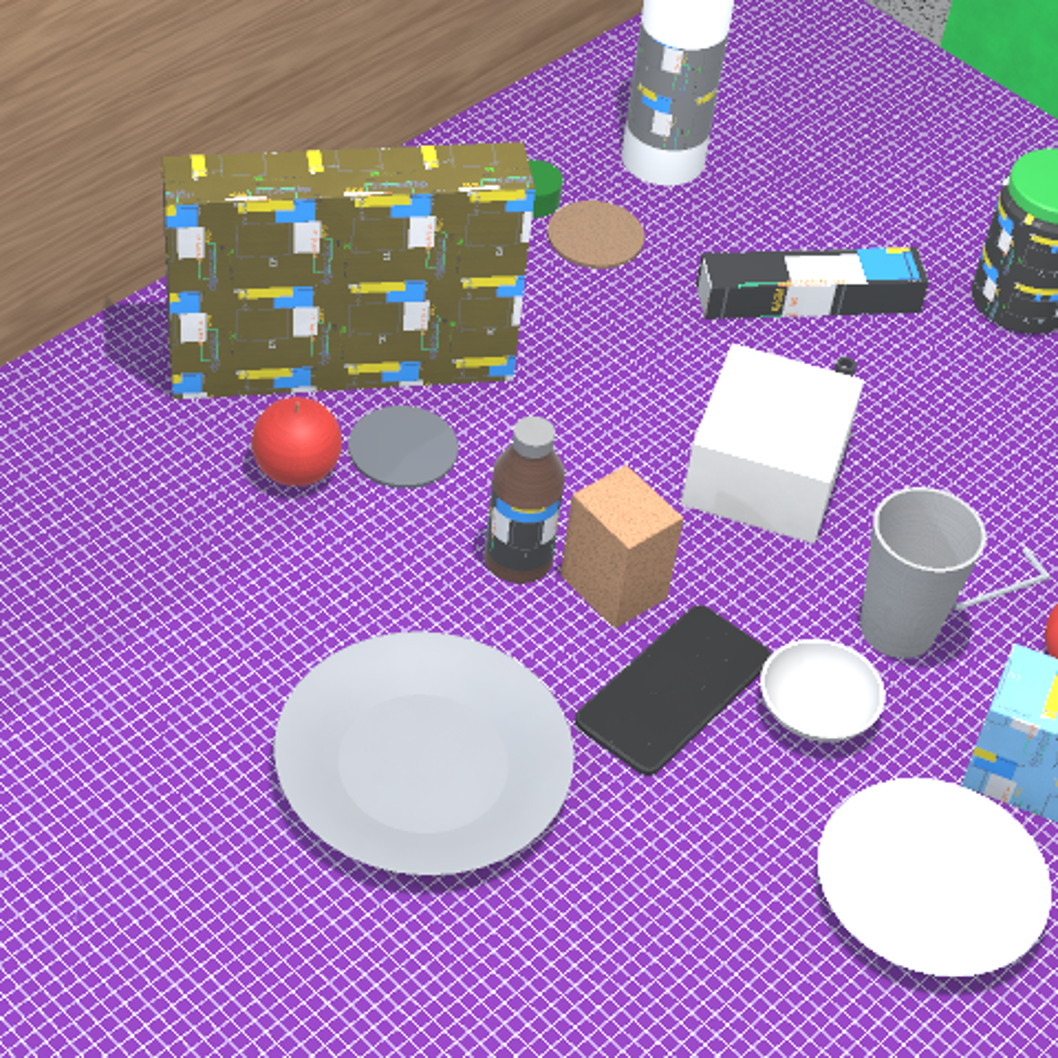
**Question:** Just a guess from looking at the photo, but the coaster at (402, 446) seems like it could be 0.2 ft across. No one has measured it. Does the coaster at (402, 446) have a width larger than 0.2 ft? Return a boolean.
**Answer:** True

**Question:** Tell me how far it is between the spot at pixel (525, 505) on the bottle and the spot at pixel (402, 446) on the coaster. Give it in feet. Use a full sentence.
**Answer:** Between the spot at pixel (525, 505) on the bottle and the spot at pixel (402, 446) on the coaster, the distance is 0.6 ft.

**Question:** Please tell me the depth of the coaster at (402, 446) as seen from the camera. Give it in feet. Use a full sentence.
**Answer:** The camera depth at the coaster at (402, 446) is 6.2 ft.

